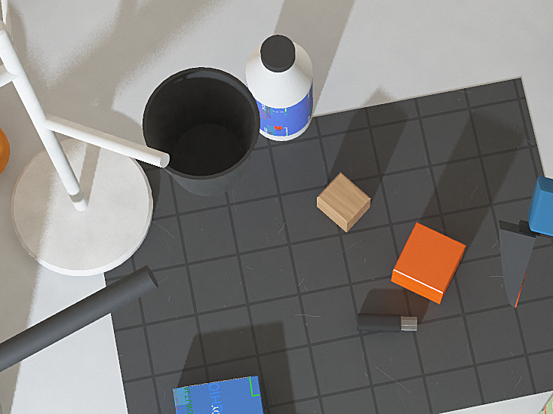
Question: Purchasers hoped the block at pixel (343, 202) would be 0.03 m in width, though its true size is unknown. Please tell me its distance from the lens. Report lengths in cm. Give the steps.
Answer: Actual span ≈ 4.1 cm
Opposite edges: (326, 187), (360, 216)
Span in pixels = √((360 - 326)² + (216 - 187)²) = 45 px
Focal length ≈ 1910 px
Depth = focal length · actual span / span in pixels = 1910 · 4.1 / 45 = 174.0 cm
